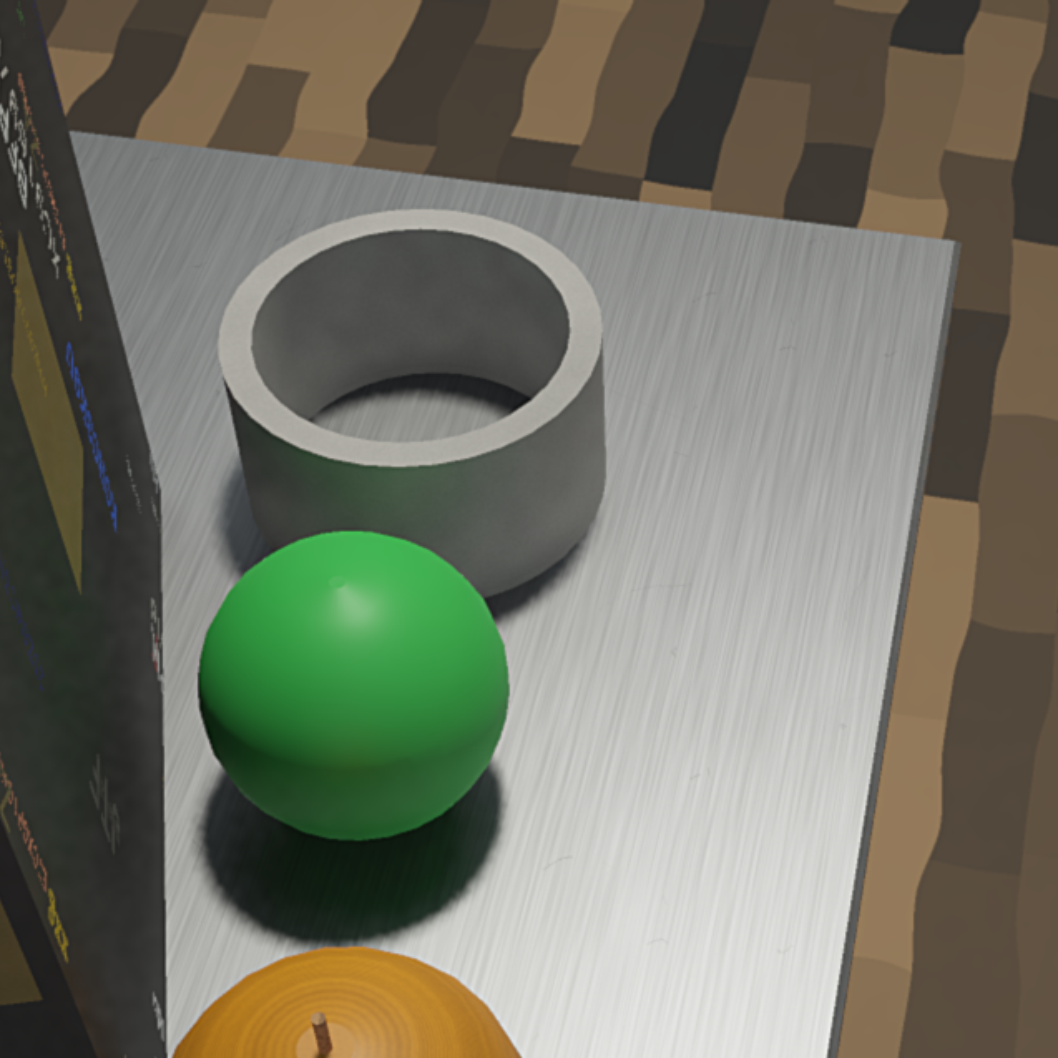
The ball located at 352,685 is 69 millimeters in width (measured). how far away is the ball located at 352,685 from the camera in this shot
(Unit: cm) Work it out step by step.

Physical span = 6.9 cm (as stated)
Endpoints: (198, 685), (509, 685)
Apparent span = 509 - 198 = 311 px
Focal length ≈ 2180 px
Depth = focal length × physical span / apparent span = 2180 × 6.9 / 311 = 48.4 cm
